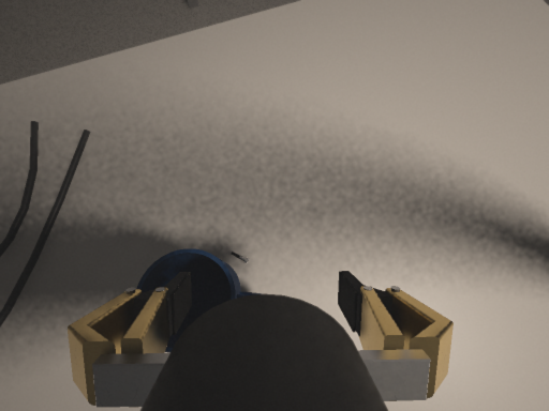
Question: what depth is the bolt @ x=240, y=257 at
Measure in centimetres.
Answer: 26.6 centimeters.

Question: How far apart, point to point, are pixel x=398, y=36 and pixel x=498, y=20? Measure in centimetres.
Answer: 18.2 centimeters.

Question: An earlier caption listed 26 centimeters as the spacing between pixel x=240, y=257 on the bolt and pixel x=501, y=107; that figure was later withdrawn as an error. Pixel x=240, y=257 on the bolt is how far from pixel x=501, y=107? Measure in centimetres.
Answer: 41.6 centimeters.

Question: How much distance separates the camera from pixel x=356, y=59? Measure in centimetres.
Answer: 36.1 centimeters.

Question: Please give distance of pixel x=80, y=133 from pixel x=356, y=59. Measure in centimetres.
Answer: 36.9 centimeters.

